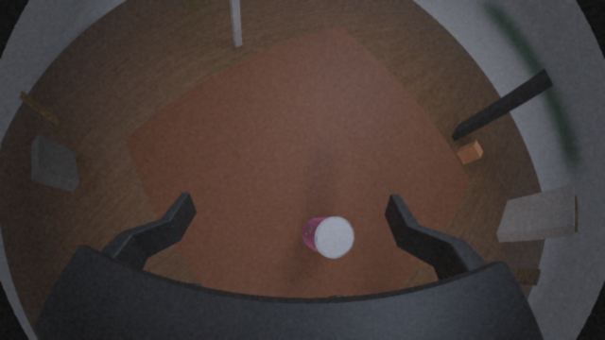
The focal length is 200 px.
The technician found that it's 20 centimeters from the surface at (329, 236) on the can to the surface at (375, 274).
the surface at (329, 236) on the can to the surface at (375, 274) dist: 20 centimeters.
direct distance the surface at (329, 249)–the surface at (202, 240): 23.3 centimeters.
